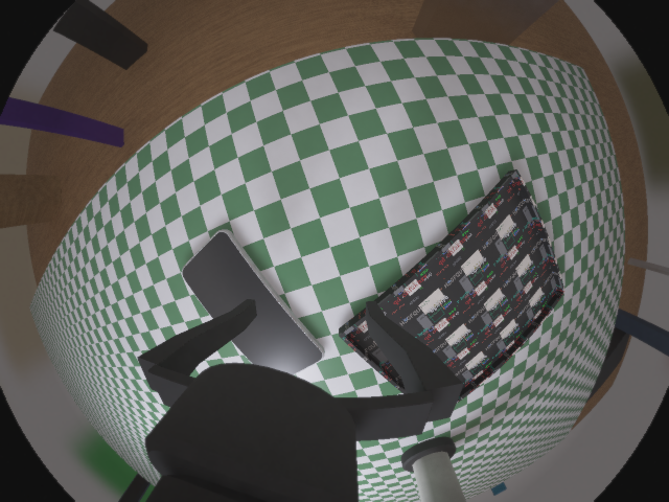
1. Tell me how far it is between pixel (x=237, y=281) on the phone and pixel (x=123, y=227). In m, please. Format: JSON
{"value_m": 0.184}
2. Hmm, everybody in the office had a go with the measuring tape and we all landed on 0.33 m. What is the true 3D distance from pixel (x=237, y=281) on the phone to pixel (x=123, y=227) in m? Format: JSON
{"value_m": 0.33}
